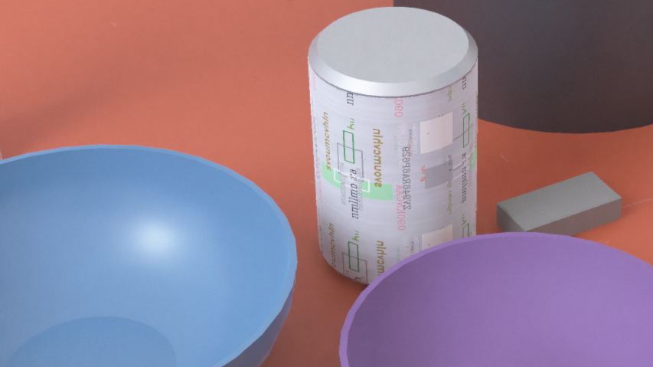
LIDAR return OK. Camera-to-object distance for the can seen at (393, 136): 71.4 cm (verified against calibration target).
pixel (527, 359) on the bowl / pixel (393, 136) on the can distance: 11.2 cm
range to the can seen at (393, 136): 71.4 cm
